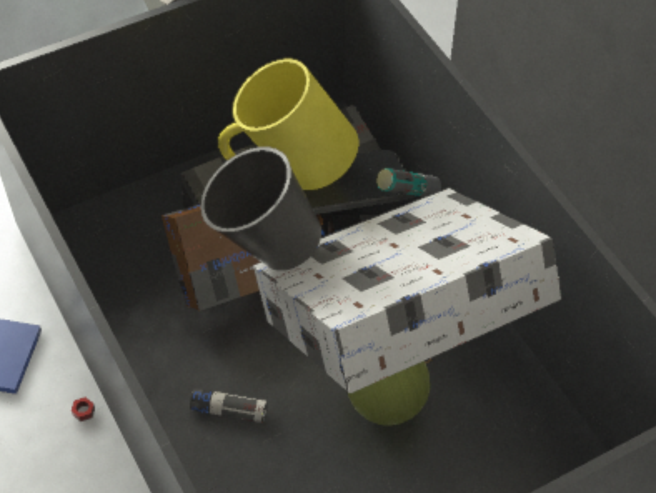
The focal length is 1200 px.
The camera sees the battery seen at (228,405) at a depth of 44.2 inches.
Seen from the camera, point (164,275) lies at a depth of 48.7 inches.
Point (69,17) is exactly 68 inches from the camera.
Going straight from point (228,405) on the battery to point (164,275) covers 7.5 inches.
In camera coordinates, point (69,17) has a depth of 68 inches.
